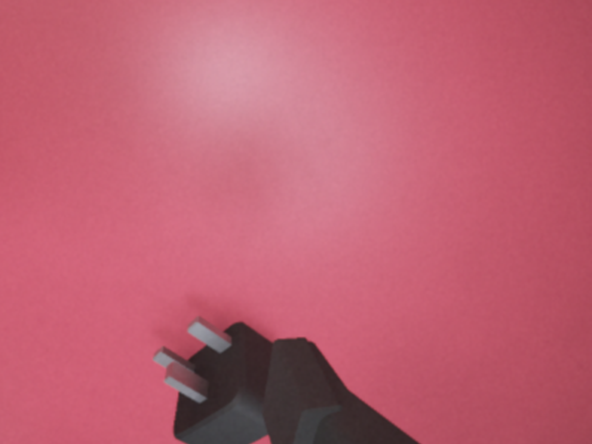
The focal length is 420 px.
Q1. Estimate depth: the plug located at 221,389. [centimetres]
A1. 13.5

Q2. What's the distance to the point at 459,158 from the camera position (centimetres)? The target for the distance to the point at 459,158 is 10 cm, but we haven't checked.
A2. 14.3

